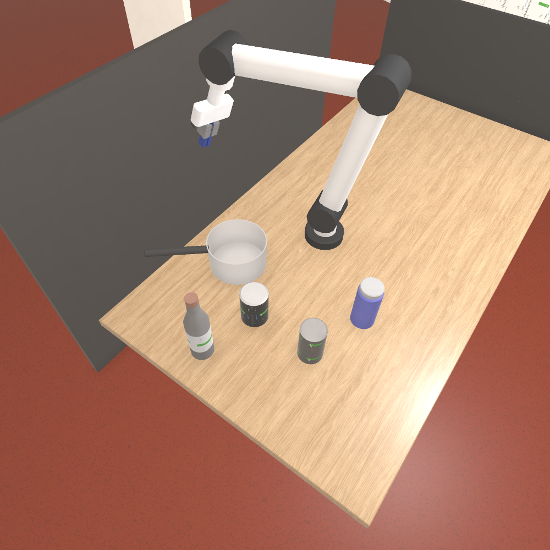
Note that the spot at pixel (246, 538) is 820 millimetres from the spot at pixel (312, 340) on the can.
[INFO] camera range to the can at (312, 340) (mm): 1046
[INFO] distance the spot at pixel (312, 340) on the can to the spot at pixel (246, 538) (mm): 820
